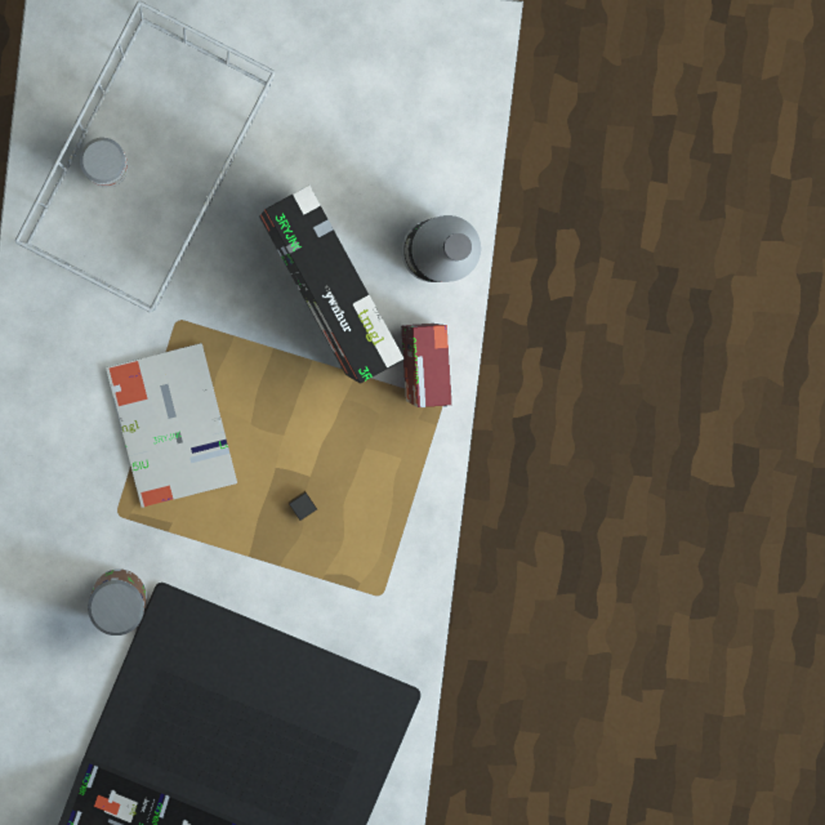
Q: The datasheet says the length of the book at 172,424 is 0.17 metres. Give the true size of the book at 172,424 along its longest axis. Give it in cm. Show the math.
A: Real size = 17.0 cm (your figure)
There's nothing to calculate: the length is 17.0 cm.
